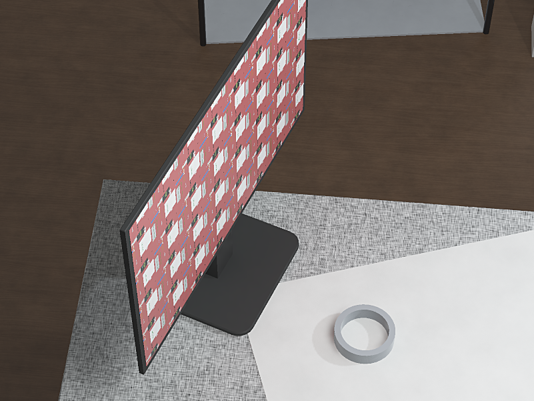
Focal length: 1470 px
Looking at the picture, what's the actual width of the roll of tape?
0.09 meters
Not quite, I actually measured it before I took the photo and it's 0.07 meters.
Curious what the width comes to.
0.07 meters
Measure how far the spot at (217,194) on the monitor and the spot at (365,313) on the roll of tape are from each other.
0.24 meters
